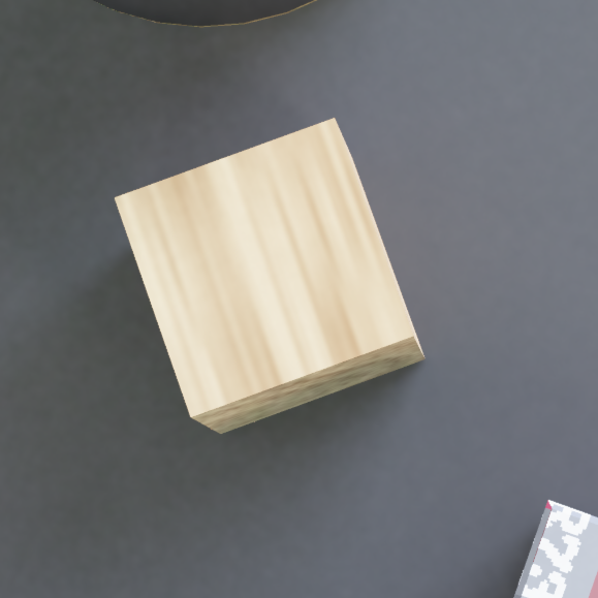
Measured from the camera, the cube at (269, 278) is 32 cm away.
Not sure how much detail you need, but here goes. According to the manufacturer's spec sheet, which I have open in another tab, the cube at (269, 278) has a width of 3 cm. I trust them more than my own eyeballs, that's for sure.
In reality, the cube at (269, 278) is 3 cm wide.
